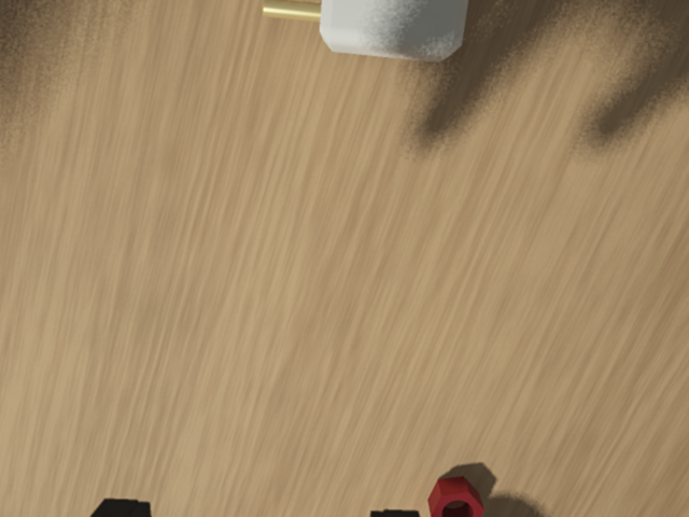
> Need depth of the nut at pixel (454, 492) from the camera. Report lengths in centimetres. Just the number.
17.7
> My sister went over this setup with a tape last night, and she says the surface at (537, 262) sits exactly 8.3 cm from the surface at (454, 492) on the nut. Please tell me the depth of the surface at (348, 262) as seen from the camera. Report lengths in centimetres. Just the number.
16.4
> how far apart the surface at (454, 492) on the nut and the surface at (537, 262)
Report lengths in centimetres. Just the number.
8.3
